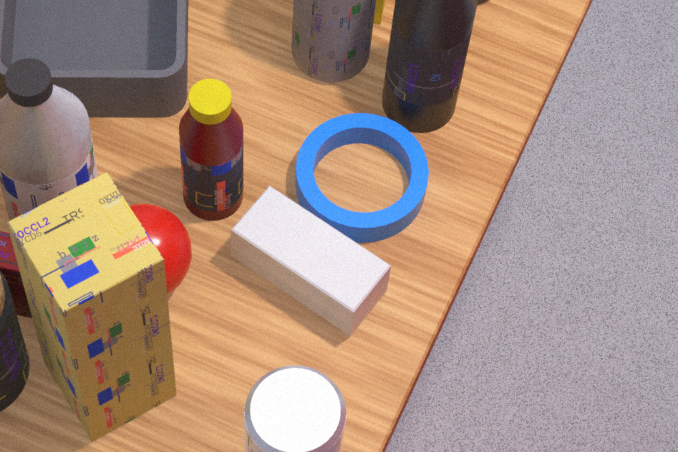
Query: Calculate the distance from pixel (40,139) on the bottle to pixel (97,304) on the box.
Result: Roughly 6.2 inches.
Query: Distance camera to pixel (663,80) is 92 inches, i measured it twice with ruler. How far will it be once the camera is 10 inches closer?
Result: 82 inches.
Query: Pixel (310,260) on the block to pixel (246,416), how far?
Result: Roughly 6.9 inches.
